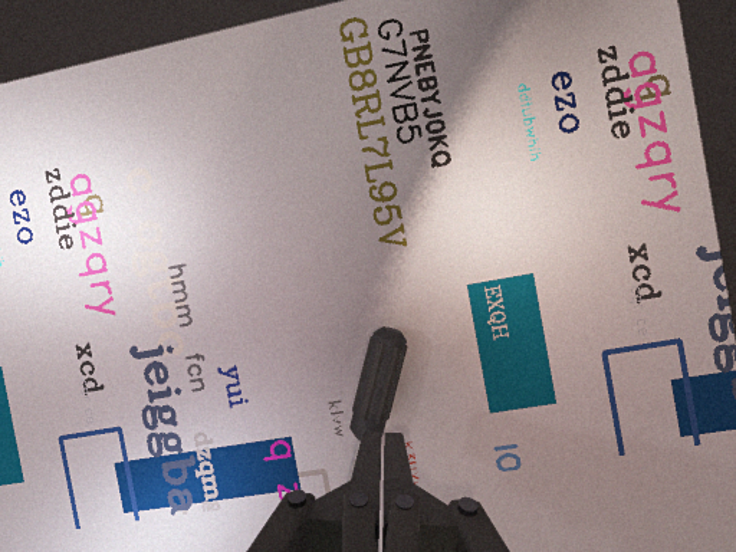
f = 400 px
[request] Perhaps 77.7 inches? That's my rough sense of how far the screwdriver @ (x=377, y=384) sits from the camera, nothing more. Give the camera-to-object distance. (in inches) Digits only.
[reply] 6.1
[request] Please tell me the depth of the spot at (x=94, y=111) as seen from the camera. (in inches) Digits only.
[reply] 6.9
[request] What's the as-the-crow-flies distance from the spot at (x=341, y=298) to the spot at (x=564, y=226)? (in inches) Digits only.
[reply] 3.8
